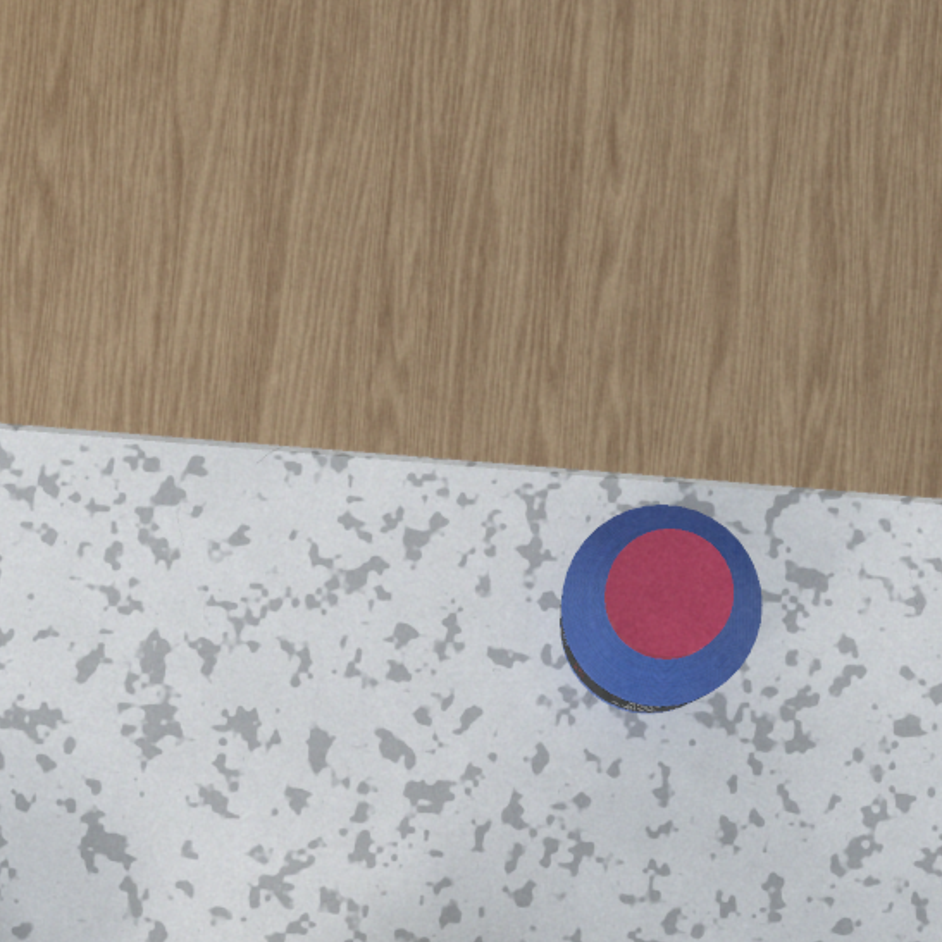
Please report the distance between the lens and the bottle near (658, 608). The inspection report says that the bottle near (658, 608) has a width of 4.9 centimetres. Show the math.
Physical size ≈ 4.9 cm (your figure)
Edge pixels: (562, 609), (760, 609)
Apparent size = 760 − 562 = 198 px
Focal length ≈ 1970 px
Depth = focal length × physical size / apparent size = 1970 × 4.9 / 198 = 48.8 cm
